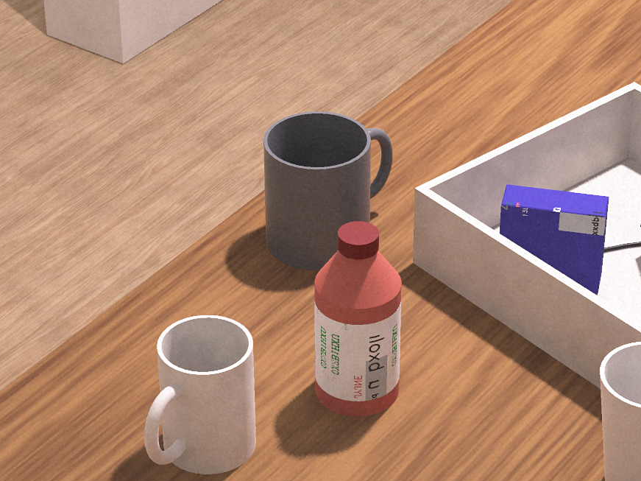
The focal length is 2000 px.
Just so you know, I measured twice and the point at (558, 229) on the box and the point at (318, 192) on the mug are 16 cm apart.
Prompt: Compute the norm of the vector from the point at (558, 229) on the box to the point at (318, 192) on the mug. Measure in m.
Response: 0.16 m.

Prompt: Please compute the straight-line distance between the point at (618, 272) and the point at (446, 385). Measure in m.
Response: 0.17 m.

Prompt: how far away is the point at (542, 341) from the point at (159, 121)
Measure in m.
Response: 1.36 m.

